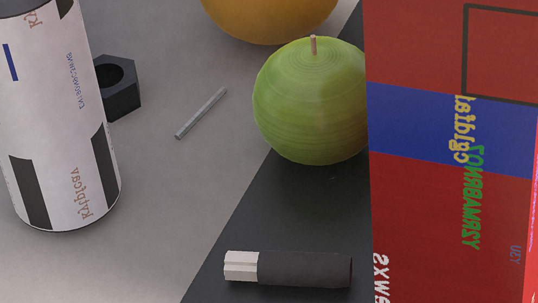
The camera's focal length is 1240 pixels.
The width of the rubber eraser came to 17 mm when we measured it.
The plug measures 15 mm across.
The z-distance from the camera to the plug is 538 mm.
